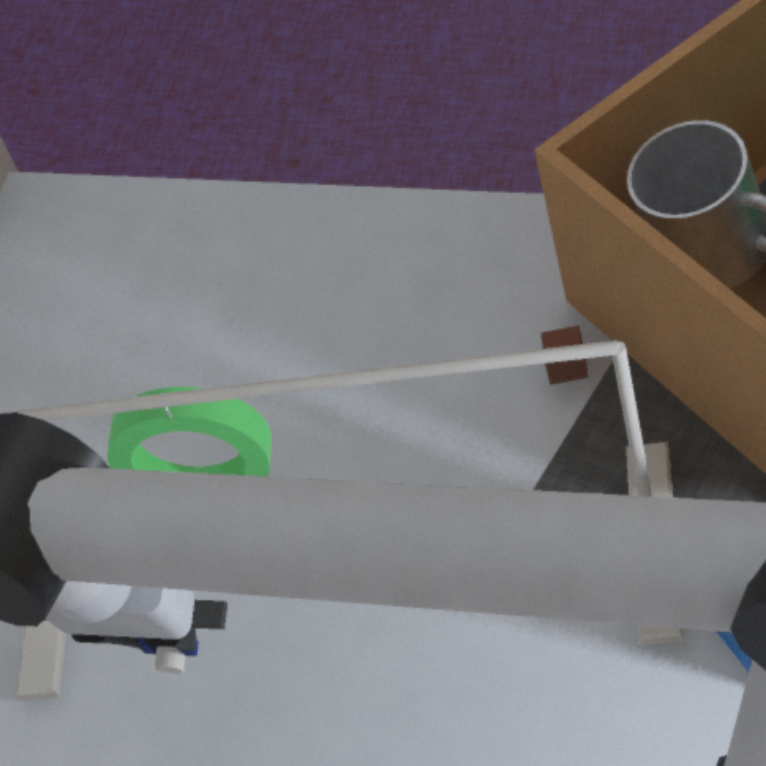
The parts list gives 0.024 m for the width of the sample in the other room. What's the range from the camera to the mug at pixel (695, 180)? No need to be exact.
It's about 1.5 m away.
